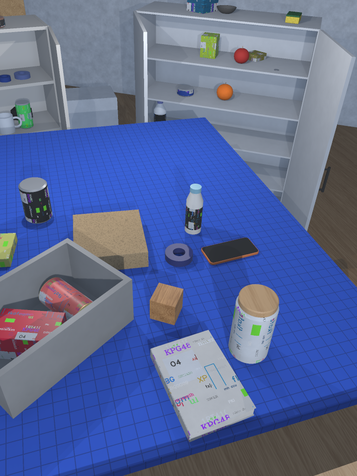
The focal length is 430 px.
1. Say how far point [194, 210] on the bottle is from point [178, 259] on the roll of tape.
Approximately 0.148m.
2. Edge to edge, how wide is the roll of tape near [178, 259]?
Approximately 0.069m.
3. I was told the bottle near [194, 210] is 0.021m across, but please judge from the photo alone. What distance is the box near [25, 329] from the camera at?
Approximately 0.808m.
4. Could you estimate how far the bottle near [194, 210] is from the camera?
Approximately 1.123m.
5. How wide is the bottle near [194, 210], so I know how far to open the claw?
Approximately 0.043m.
